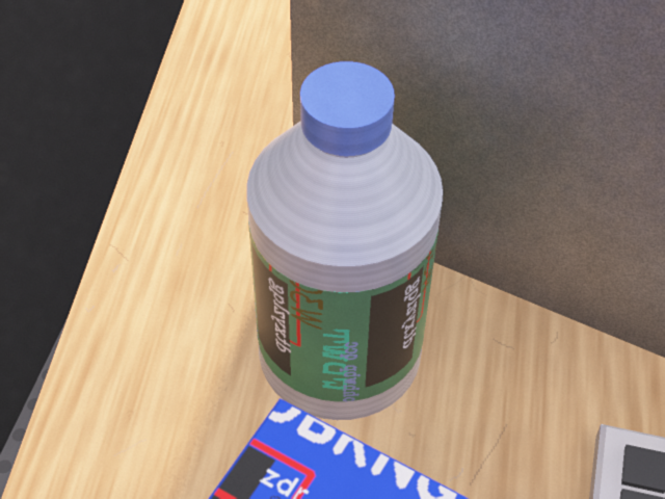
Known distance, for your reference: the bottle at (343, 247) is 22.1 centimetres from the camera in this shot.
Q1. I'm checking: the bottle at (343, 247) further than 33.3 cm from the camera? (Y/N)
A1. N.

